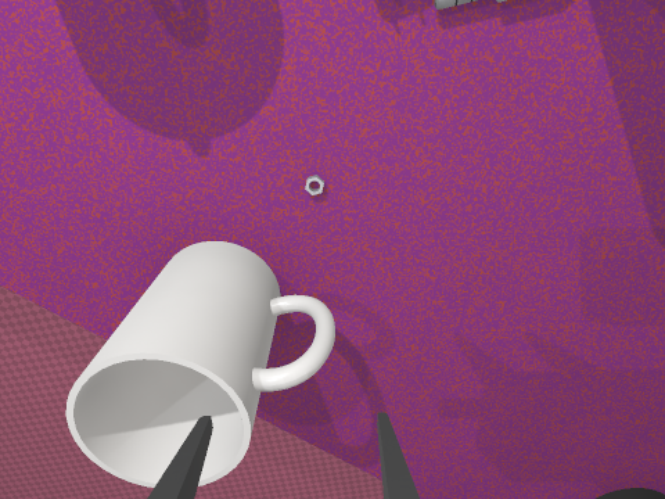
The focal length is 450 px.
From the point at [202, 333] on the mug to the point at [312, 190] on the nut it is 0.104 meters.
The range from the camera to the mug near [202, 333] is 0.193 meters.
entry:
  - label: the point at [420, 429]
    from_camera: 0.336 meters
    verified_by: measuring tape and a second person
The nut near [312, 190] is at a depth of 0.257 meters.
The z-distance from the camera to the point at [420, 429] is 0.336 meters.
